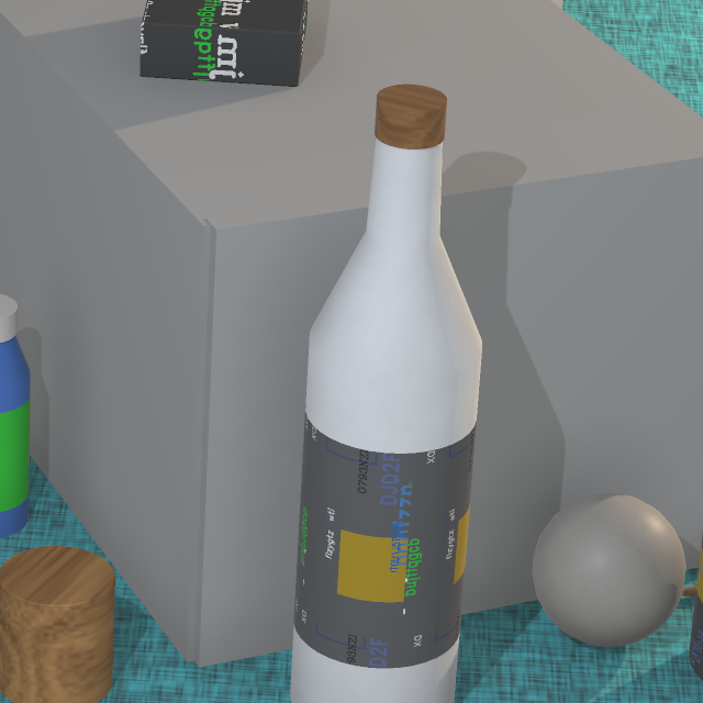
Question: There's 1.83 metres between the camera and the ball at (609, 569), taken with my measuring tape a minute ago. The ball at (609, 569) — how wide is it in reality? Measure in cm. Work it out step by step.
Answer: Distance from the camera ~ 183.0 cm, as given
Edge pixels: (554, 515), (663, 623)
Span in the image = sqrt((663 - 554)**2 + (623 - 515)**2) = 153 px
Focal length ~ 3570 px
Physical span = distance from the camera * span in the image / focal length = 183.0 * 153 / 3570 = 7.8 cm
